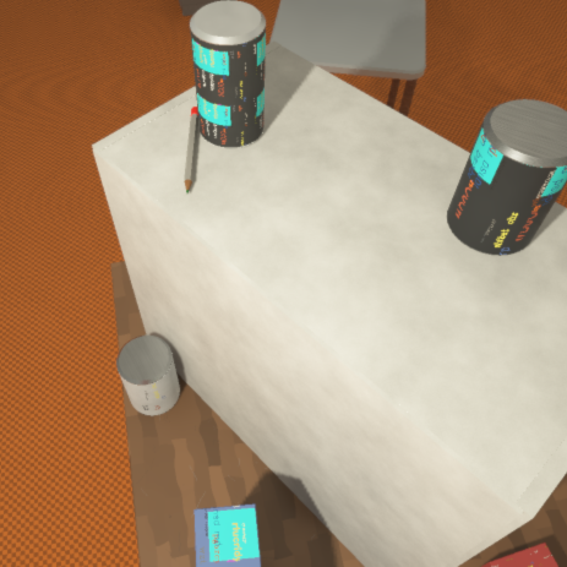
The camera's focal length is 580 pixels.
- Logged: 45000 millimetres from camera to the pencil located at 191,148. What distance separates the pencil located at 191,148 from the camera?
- About 572 millimetres, going by the photo. Is 45000 millimetres a typo?
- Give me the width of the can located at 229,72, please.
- 62 millimetres
